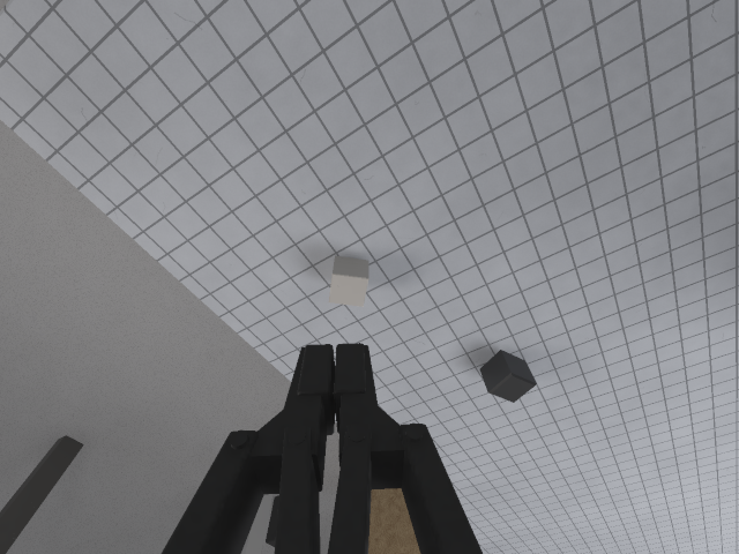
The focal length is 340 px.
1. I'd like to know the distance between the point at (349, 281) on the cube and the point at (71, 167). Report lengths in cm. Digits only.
17.3
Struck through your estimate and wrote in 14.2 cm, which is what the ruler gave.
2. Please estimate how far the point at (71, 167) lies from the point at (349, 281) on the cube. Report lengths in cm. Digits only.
14.2
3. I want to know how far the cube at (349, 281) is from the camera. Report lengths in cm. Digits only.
17.5
